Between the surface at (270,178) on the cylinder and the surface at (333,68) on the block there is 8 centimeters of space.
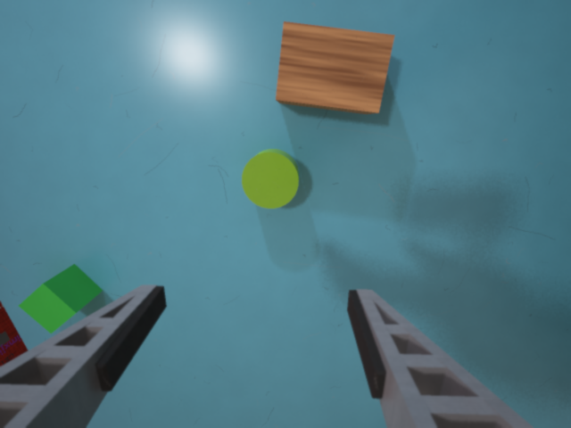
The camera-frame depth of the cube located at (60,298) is 24 centimeters.
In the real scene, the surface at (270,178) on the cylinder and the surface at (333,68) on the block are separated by 8 centimeters, point to point.
